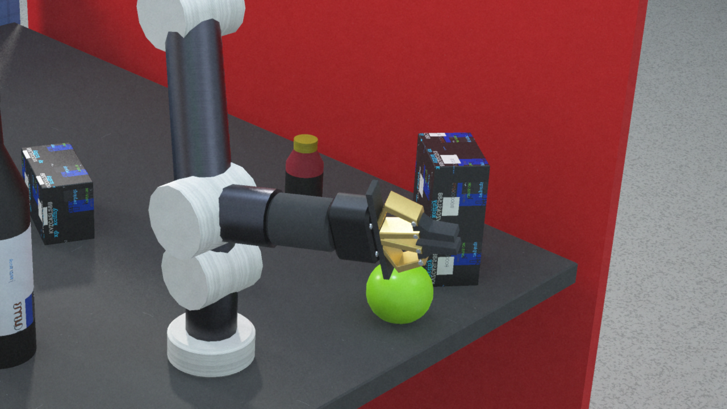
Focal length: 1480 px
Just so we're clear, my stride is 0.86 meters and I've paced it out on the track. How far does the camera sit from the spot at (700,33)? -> roughly 5.57 meters
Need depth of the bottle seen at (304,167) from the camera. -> roughly 1.85 meters
